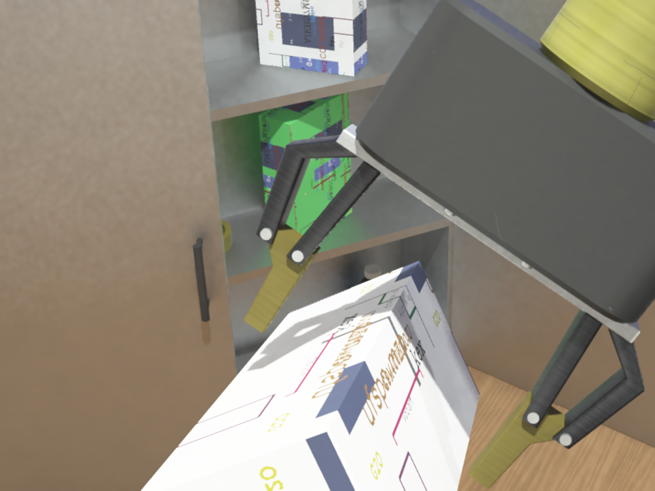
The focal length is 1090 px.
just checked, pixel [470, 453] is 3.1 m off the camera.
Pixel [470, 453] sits 3.1 m from the camera.
